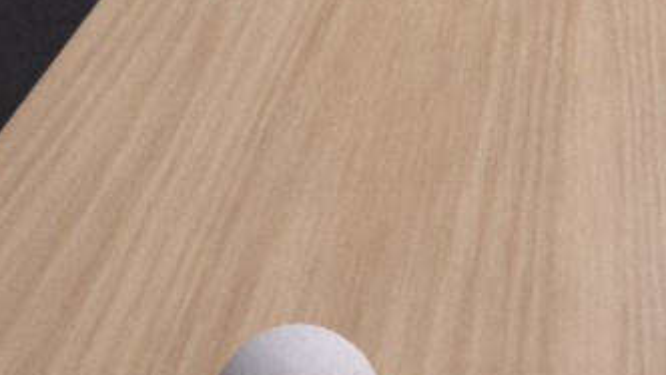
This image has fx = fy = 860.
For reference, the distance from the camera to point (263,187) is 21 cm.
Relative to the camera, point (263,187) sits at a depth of 21 cm.
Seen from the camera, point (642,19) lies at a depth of 24.8 cm.
